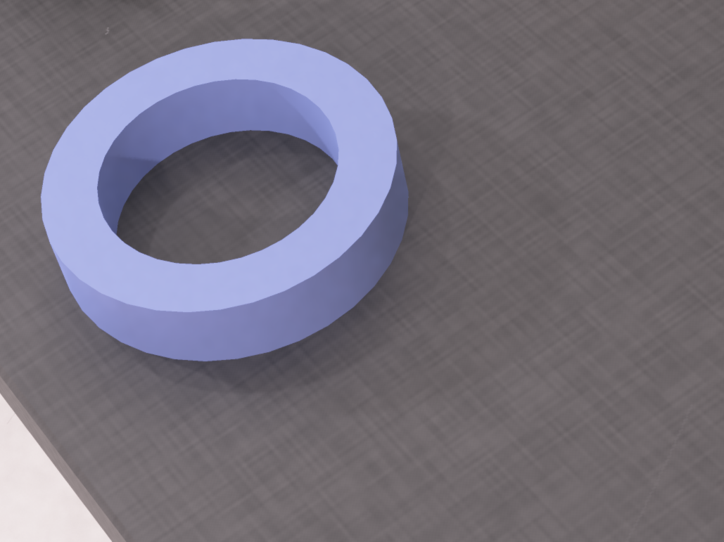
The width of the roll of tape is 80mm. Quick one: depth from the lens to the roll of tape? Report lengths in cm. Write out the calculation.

True span: about 8.0 cm, as given
Edge pixels: (49, 239), (401, 161)
Apparent span = sqrt((401 - 49)^2 + (239 - 161)^2) = 361 px
Focal length: about 2200 px
Distance = focal length * true span / apparent span = 2200 * 8.0 / 361 = 48.8 cm
